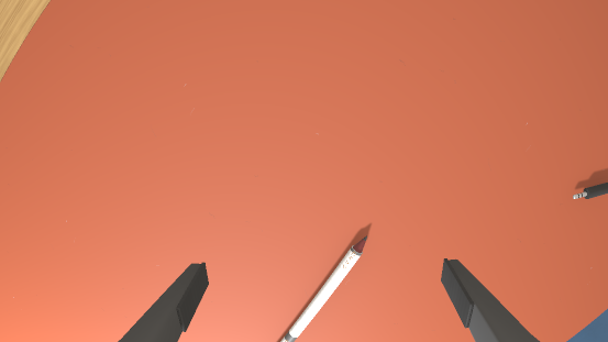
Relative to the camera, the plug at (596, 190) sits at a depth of 226 mm.
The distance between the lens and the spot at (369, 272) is 266 mm.
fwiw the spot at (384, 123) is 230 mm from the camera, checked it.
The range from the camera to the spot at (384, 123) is 230 mm.
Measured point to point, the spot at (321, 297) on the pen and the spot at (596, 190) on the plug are 236 mm apart.
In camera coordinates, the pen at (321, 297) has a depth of 264 mm.
